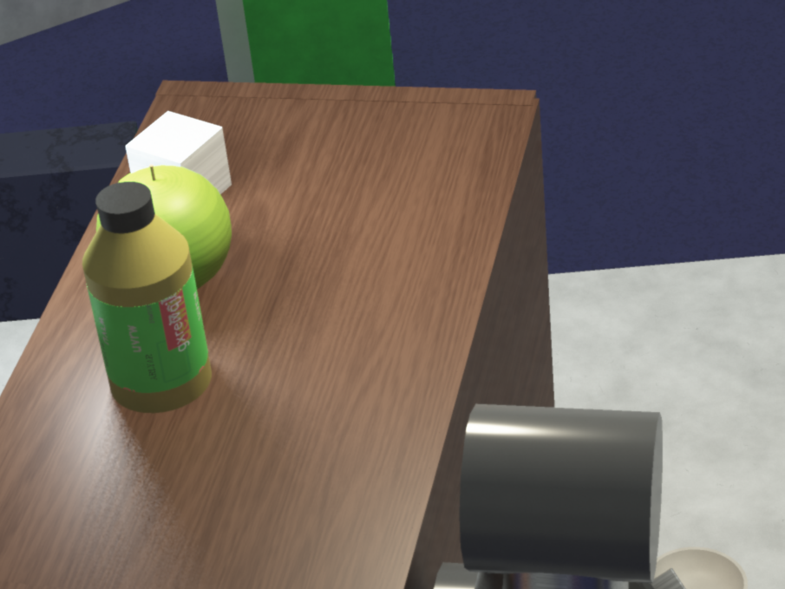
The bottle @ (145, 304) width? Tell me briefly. It's about 2.3 inches across.
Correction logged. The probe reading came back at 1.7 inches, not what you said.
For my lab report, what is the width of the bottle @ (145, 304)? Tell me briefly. 1.7 inches wide.
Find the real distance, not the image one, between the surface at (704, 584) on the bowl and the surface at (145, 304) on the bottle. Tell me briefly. 21.9 inches
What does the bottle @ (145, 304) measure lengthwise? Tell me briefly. It's 4 inches long.
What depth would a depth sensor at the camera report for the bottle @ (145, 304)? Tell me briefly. It's 33.5 inches away.
